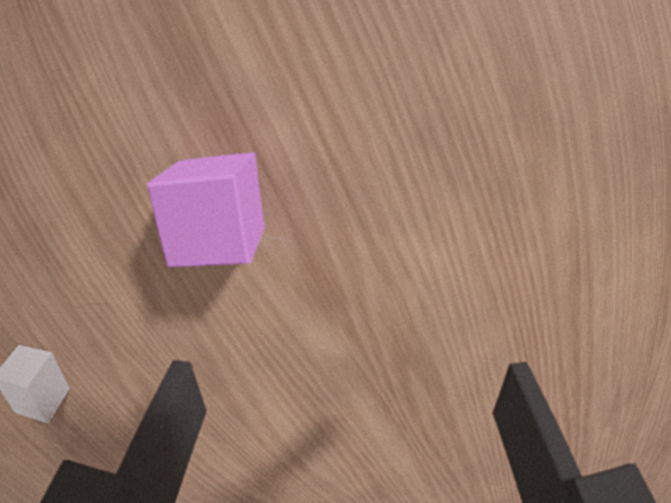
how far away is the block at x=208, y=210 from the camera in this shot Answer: 9.3 cm
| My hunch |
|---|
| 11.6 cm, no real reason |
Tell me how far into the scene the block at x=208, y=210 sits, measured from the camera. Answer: 9.3 cm
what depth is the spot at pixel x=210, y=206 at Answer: 9.3 cm
